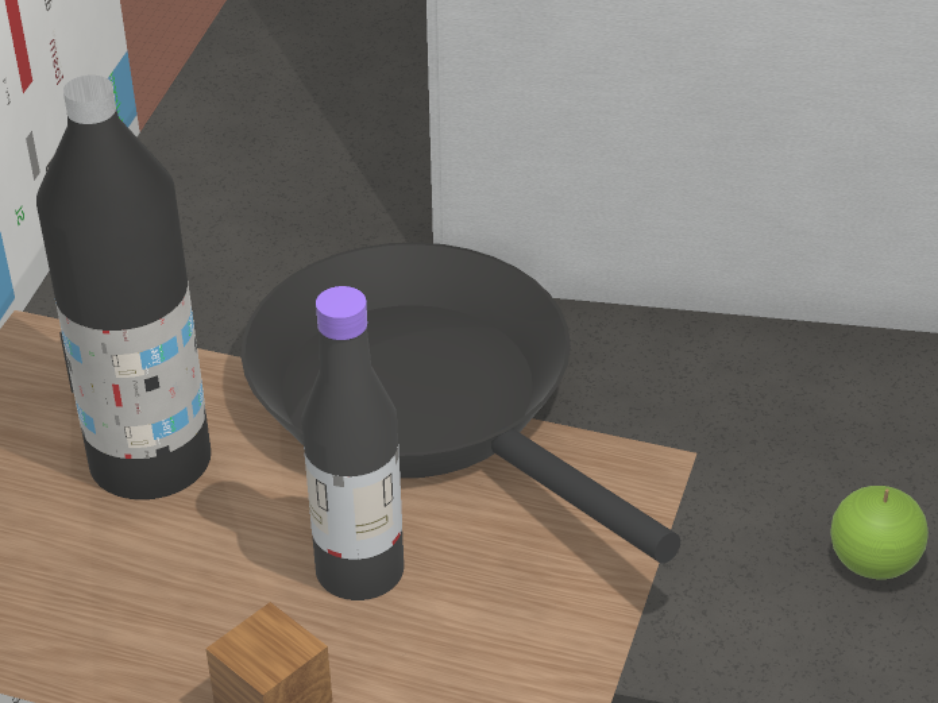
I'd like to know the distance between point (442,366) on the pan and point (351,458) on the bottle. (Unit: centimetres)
Roughly 26.9 cm.
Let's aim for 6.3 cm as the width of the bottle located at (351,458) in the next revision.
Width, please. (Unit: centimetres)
Roughly 5.9 cm.
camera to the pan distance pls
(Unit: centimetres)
Roughly 145.3 cm.
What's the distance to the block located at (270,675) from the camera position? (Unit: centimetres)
Roughly 117.2 cm.
